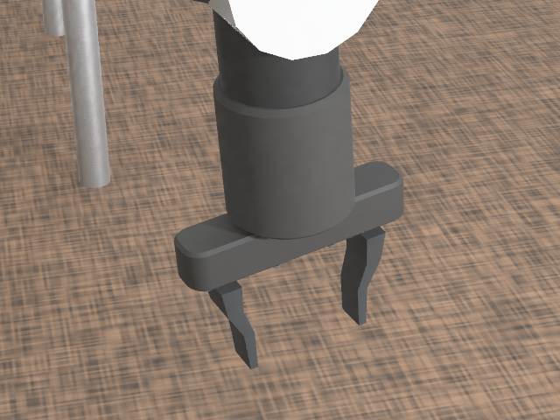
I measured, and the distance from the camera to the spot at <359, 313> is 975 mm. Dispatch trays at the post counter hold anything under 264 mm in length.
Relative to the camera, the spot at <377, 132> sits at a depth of 1597 mm.
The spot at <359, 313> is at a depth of 975 mm.
